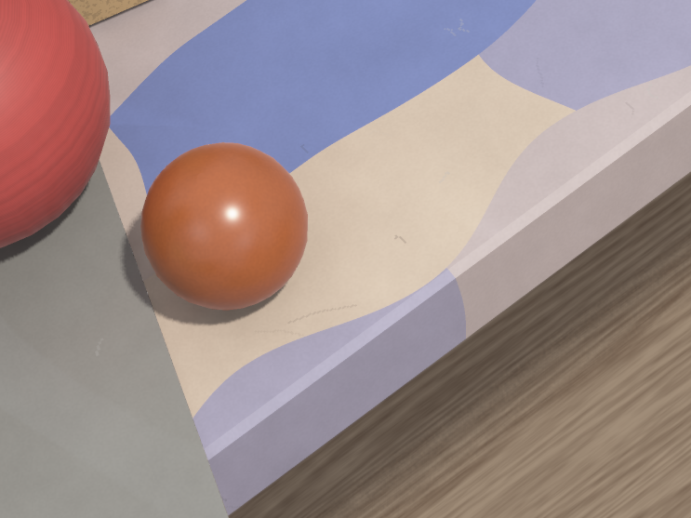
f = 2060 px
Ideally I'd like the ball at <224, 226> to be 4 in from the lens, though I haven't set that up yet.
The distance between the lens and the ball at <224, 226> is 19 in.
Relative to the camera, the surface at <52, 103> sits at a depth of 19 in.
